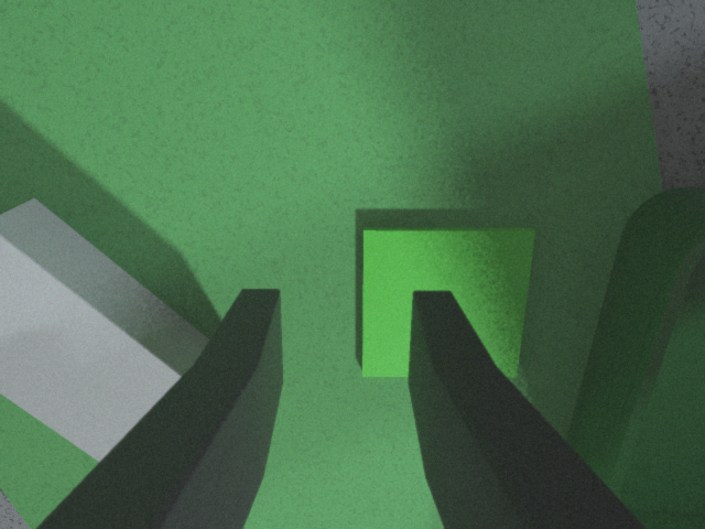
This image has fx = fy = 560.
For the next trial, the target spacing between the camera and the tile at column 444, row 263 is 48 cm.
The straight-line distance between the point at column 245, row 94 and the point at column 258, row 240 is 4.6 cm.
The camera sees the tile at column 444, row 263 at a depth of 18.3 cm.
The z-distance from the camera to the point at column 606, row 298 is 18.9 cm.
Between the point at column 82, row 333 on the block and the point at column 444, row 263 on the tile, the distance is 11.4 cm.
